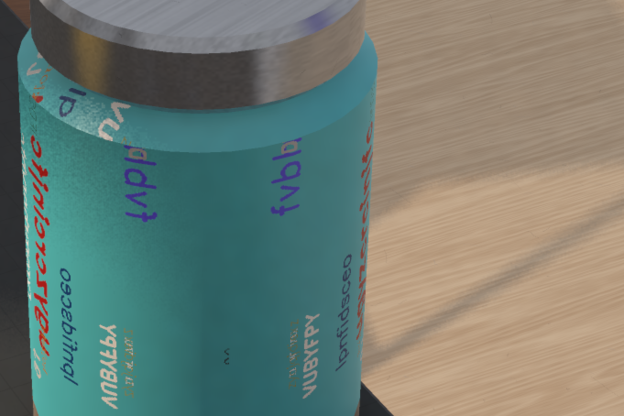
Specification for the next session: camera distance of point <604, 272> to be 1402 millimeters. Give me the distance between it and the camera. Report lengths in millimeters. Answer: about 1668mm
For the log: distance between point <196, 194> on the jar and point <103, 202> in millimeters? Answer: about 18mm
